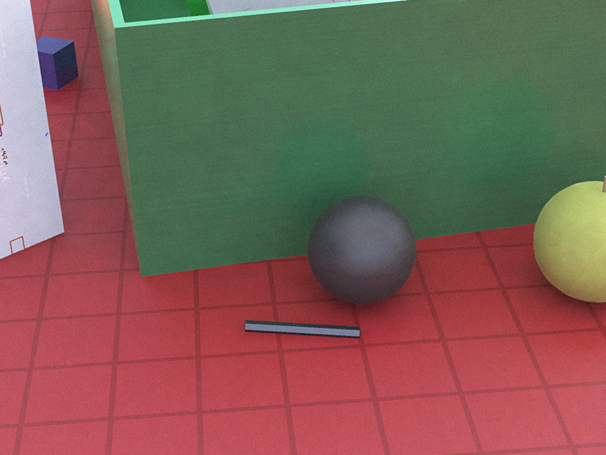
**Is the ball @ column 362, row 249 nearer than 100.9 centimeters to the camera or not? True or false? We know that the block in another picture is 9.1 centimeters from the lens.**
true

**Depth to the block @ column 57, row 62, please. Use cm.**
94.9 centimeters

